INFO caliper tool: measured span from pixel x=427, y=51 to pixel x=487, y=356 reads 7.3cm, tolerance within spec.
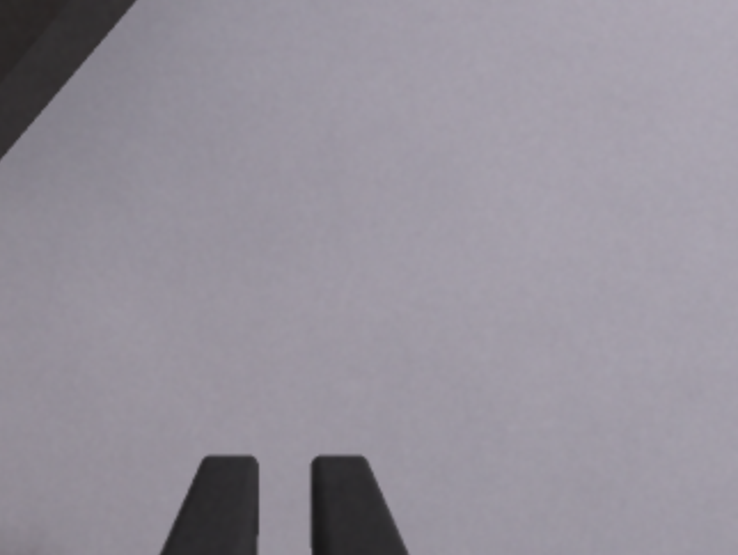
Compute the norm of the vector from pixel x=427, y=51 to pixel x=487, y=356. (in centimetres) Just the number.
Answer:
7.3
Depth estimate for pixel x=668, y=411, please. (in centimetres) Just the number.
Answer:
23.7
